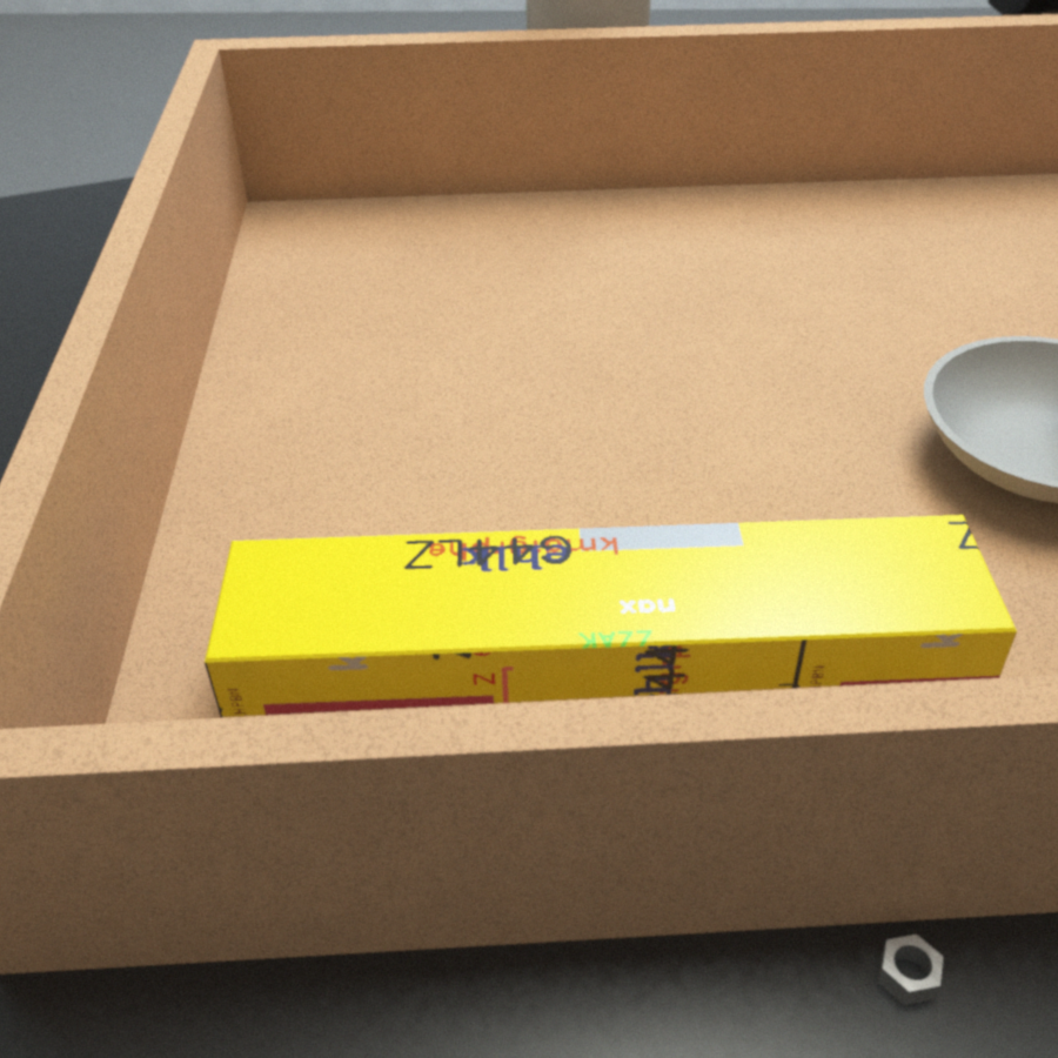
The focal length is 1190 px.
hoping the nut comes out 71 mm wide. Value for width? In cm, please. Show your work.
Depth ≈ 27.3 cm
Edge pixels: (881, 966), (940, 973)
Size in the image = √((940 - 881)² + (973 - 966)²) = 59 px
True size = depth × size in the image / focal length = 27.3 × 59 / 1190 = 1.4 cm
